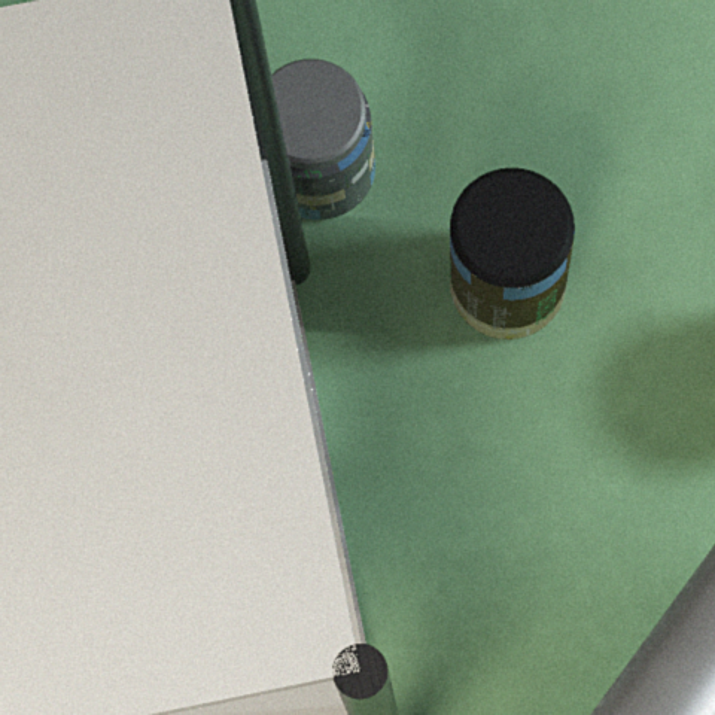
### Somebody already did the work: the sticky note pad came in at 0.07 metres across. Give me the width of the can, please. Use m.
0.06 metres

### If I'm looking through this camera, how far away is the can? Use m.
1.35 metres

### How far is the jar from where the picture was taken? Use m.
1.39 metres

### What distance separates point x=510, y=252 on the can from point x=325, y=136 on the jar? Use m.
0.12 metres

